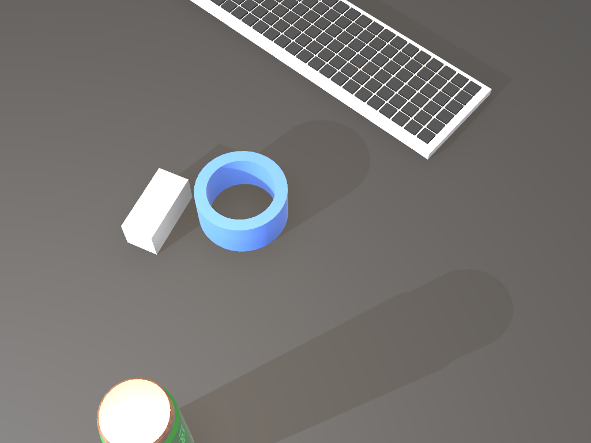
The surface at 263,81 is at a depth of 98.8 cm.
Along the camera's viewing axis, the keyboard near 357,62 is 98.1 cm out.
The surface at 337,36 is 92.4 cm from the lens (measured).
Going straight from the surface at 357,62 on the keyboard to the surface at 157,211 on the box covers 29.8 cm.
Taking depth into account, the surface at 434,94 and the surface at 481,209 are 14.9 cm apart.
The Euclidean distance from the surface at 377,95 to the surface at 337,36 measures 10 cm.
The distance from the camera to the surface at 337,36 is 92.4 cm.
